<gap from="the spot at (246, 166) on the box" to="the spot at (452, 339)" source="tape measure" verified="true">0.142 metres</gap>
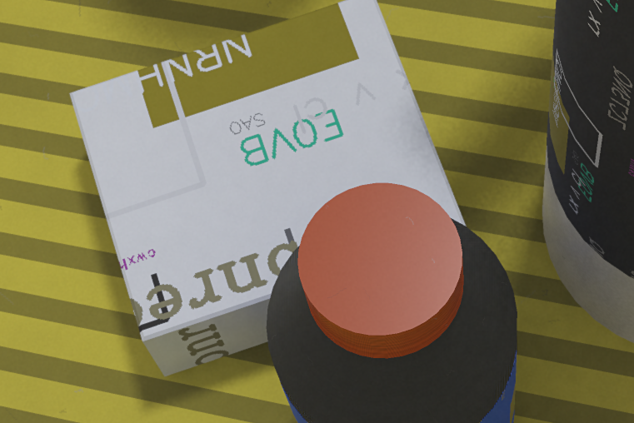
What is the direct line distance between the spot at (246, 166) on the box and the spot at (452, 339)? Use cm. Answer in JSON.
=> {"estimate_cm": 14.2}
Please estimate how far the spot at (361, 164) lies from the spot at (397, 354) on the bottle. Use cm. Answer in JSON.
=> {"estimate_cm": 13.5}
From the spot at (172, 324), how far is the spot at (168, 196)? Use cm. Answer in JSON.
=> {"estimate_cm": 4.5}
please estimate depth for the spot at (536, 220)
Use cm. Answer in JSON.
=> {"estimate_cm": 54.6}
